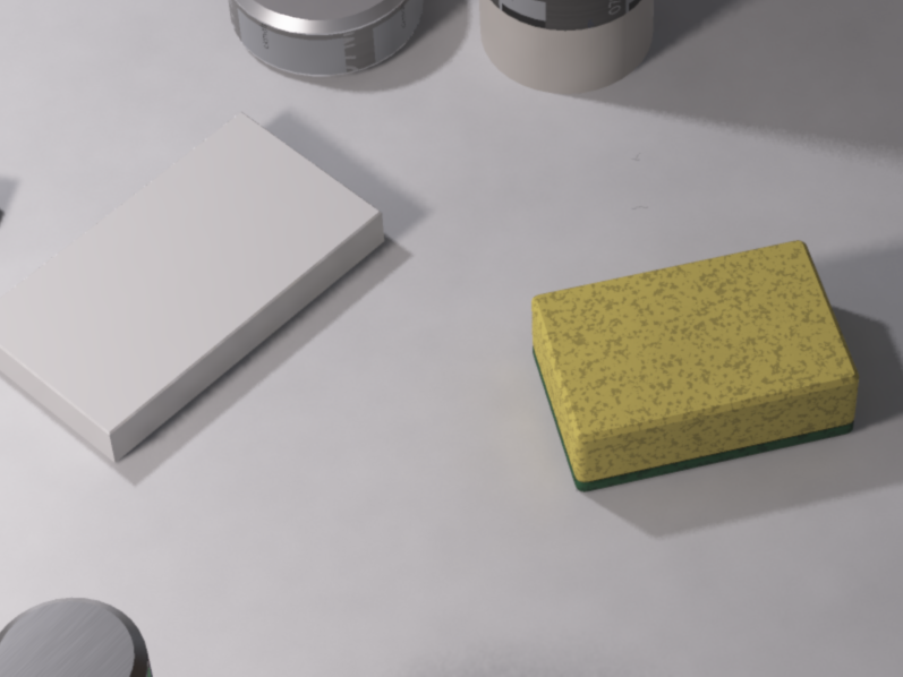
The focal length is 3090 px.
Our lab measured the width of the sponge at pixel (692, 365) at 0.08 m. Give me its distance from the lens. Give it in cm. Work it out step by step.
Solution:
Real size ≈ 8.0 cm (given)
Edge pixels: (673, 266), (717, 462)
Apparent size = √((717 - 673)² + (462 - 266)²) = 201 px
Distance = focal length · real size / apparent size = 3090 · 8.0 / 201 = 123.0 cm
